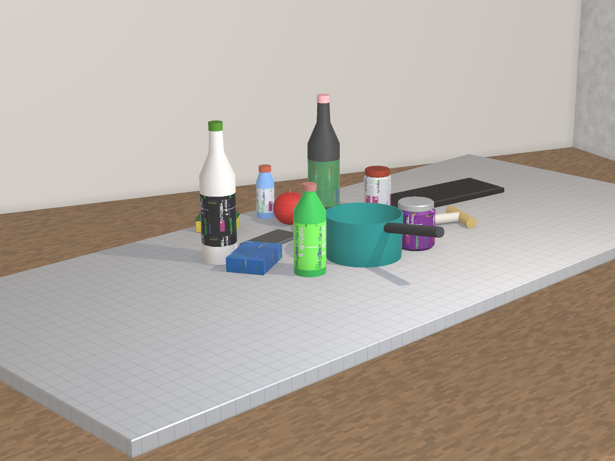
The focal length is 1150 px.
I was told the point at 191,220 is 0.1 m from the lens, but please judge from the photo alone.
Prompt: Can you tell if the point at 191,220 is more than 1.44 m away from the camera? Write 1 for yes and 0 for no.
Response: 1

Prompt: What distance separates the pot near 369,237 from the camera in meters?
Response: 2.39 m, roughly.

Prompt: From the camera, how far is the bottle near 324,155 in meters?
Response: I'd estimate 2.68 m.

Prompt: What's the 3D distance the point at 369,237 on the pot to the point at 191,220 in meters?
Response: My estimate is 3.01 m.

